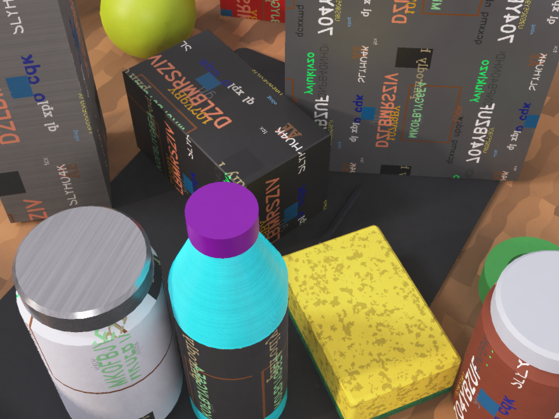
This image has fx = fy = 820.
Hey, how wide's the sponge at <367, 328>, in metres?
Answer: 0.071
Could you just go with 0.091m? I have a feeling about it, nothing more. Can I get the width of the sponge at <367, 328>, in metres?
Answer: 0.071
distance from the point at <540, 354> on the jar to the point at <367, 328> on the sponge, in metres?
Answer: 0.11
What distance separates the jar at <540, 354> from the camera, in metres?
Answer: 0.352
